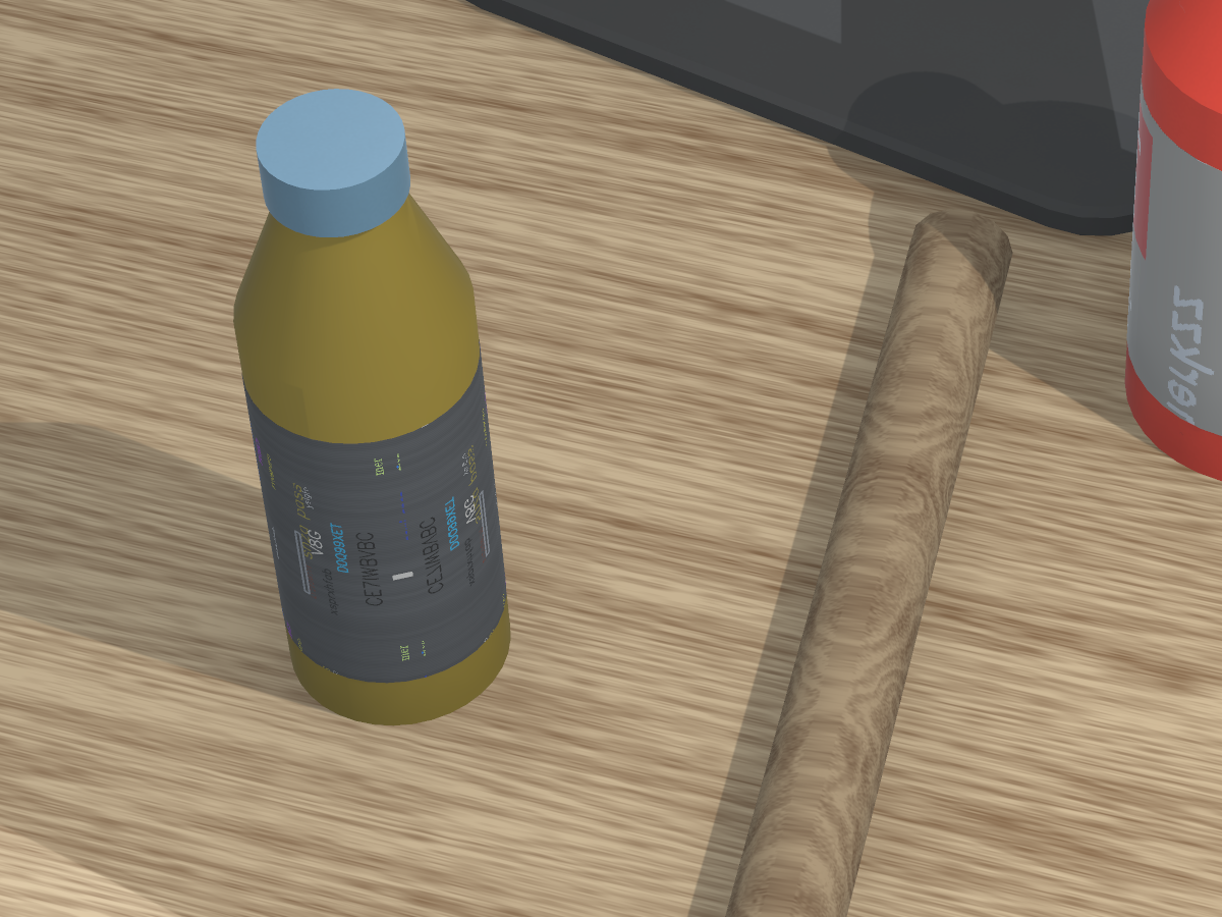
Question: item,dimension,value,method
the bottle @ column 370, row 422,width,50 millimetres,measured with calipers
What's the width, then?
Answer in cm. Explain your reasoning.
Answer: Physical size ≈ 5.0 cm (as stated)
No estimate is needed, so the answer is 5.0 cm.
